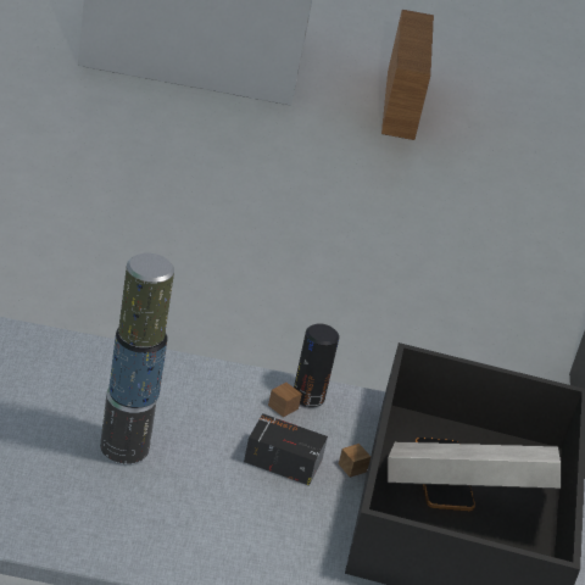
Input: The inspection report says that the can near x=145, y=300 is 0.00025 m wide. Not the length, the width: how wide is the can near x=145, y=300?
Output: 0.00025 m can't be right. It looks like about 0.06 m.
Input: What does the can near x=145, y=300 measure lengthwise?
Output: 0.13 m
